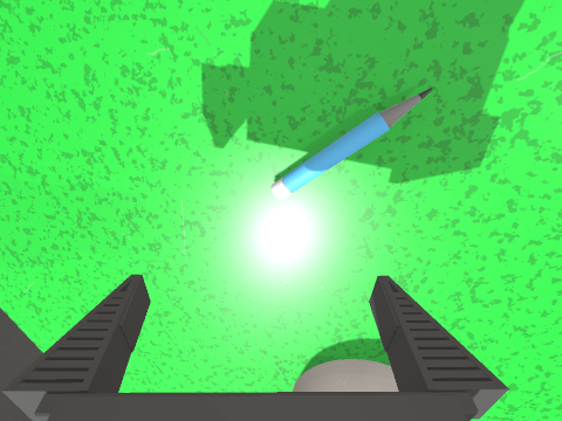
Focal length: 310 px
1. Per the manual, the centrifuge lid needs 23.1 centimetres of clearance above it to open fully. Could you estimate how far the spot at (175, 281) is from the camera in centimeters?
about 24 centimetres
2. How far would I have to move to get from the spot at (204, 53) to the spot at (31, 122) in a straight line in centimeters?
about 13.2 centimetres
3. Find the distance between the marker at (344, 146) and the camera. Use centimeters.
about 16.6 centimetres
